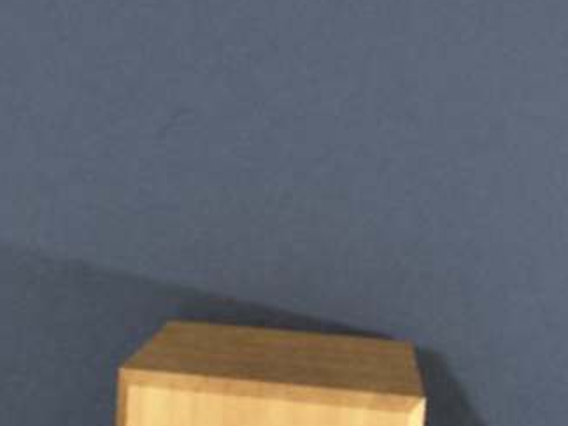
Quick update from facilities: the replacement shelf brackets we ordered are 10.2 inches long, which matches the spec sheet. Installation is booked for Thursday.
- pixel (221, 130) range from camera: 5.5 inches
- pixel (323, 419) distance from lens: 4.2 inches
